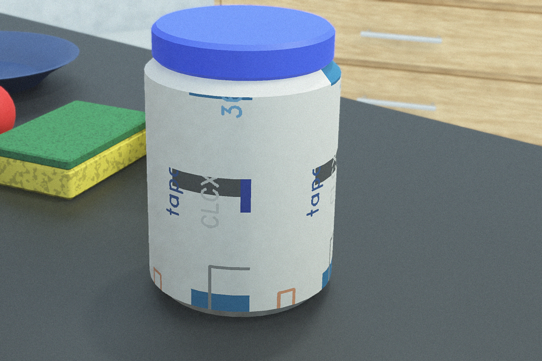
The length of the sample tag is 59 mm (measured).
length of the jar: 142 mm
